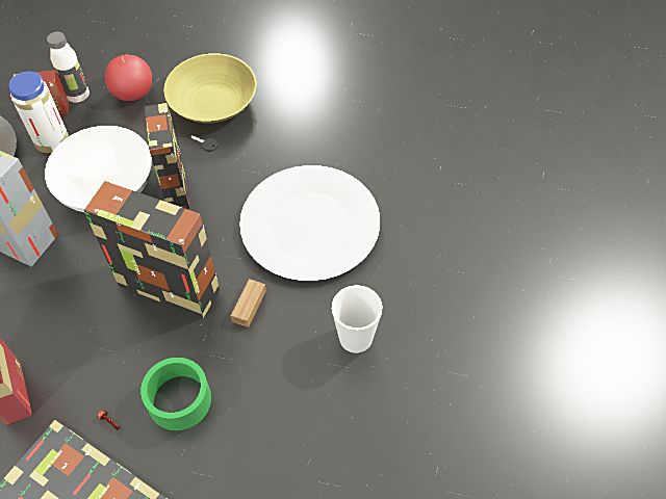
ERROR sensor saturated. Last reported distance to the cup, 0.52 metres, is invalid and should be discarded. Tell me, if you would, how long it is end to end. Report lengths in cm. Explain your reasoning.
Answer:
Depth ~ 119.3 cm
Edge pixels: (356, 286), (356, 351)
Span in the image = 351 - 286 = 65 px
Focal length ~ 810 px
Actual span = depth * span in the image / focal length = 119.3 * 65 / 810 = 9.6 cm
